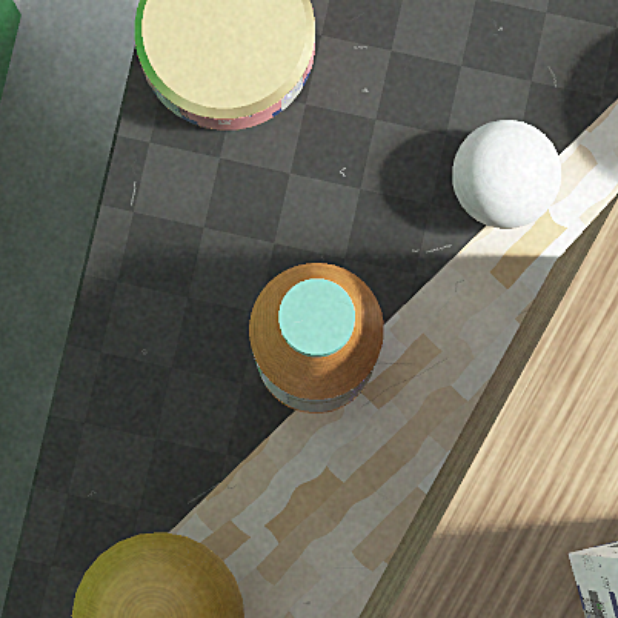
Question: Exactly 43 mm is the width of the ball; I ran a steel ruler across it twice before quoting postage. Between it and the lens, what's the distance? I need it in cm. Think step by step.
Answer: Actual span ~ 4.3 cm (as stated)
Edge pixels: (452, 174), (560, 174)
Span in pixels = 560 - 452 = 108 px
Focal length ~ 1950 px
Depth = focal length * actual span / span in pixels = 1950 * 4.3 / 108 = 77.6 cm
